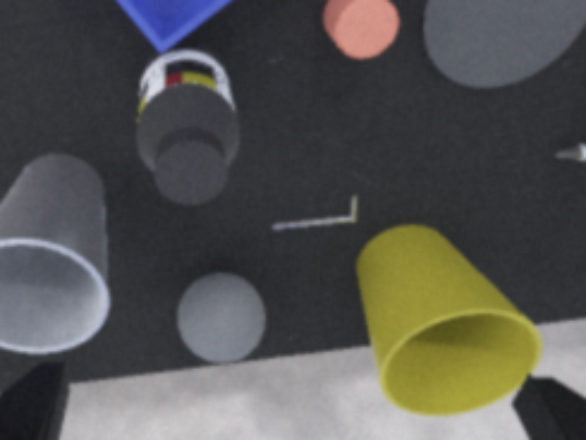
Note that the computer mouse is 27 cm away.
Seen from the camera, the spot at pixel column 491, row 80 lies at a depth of 33 cm.
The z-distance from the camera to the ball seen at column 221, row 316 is 34 cm.
